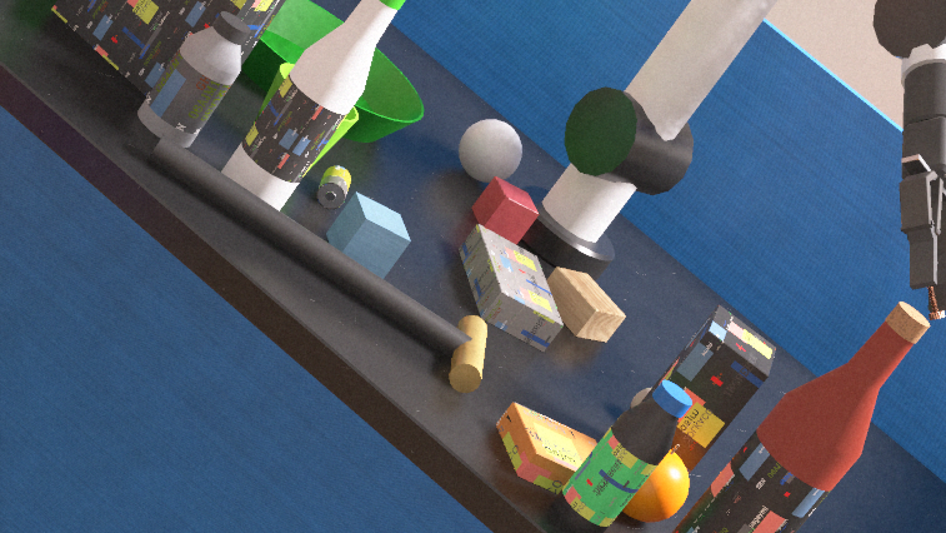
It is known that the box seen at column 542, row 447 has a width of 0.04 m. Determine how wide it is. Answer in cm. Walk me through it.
True size ≈ 4.0 cm (given)
There's nothing to calculate: the width is 4.0 cm.
